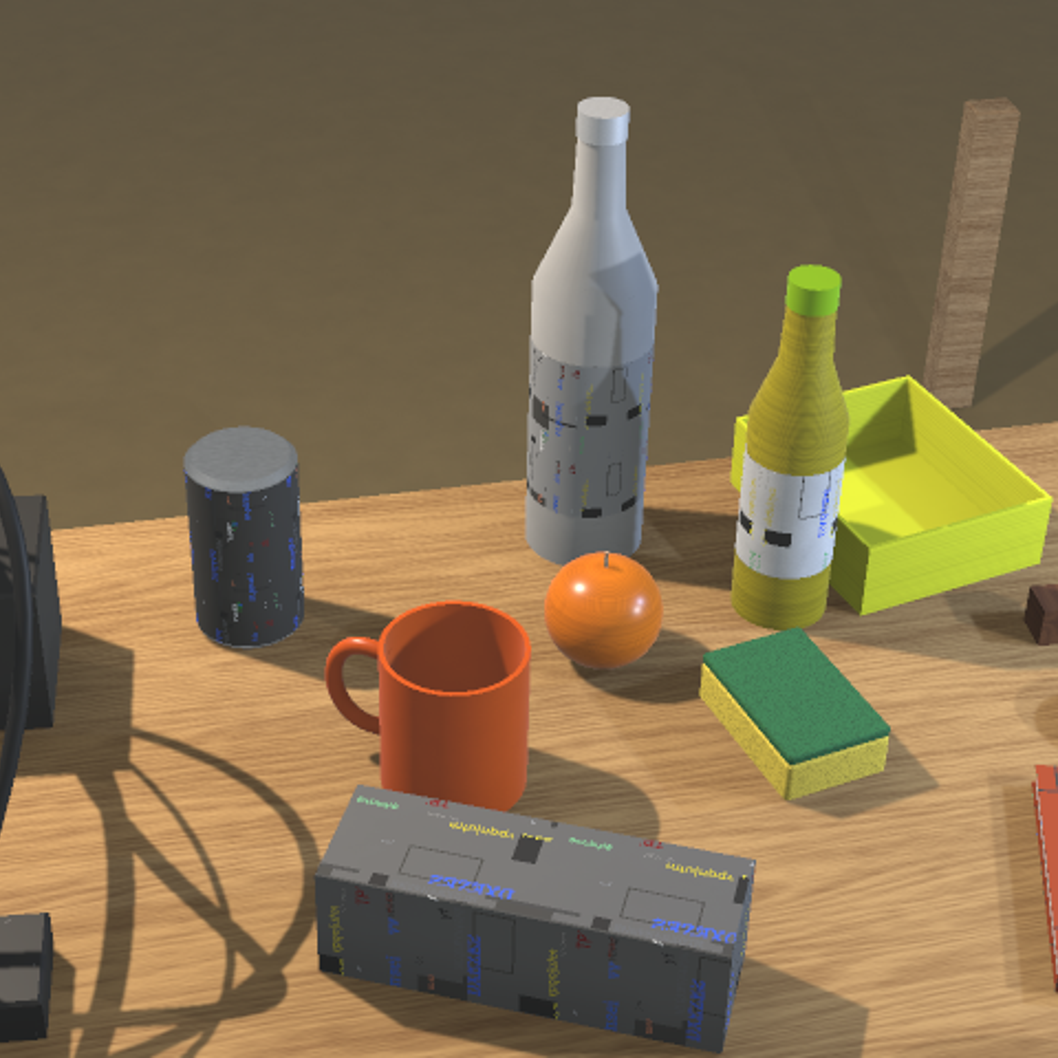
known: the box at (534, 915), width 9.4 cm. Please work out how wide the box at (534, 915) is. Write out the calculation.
Actual size = 9.4 cm, as given
So the width is 9.4 cm.
